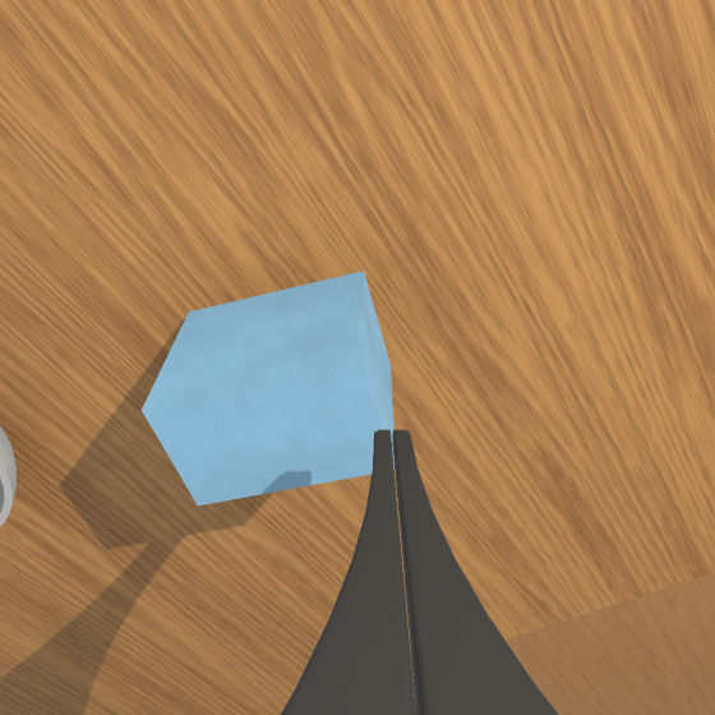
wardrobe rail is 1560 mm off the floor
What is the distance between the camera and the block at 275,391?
174 mm

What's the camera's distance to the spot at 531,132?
189 mm

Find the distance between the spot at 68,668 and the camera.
362 mm

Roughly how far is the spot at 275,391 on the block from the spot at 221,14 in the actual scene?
106 mm

